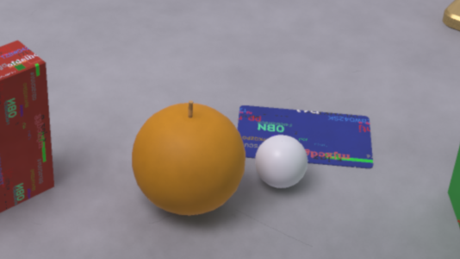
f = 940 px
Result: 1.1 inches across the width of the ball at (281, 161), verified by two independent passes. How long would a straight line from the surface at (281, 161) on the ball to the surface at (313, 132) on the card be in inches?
2.6
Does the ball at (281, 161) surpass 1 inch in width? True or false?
True
